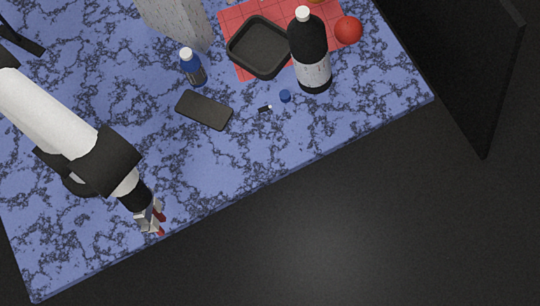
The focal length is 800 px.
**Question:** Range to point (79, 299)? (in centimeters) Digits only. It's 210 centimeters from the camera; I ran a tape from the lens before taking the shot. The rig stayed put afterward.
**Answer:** 210

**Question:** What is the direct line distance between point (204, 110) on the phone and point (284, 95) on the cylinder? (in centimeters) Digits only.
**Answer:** 17

